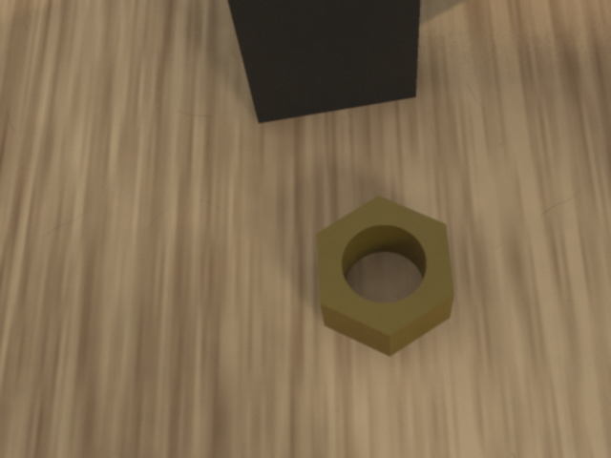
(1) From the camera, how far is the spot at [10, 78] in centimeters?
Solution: 33.2 cm
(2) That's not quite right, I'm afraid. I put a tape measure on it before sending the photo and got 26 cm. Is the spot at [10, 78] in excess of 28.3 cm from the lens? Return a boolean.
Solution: false
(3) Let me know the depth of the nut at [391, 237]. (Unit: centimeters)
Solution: 21.9 cm
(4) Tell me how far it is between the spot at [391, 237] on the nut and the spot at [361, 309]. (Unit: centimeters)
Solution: 2.3 cm
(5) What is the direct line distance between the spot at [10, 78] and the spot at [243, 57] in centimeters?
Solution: 8 cm
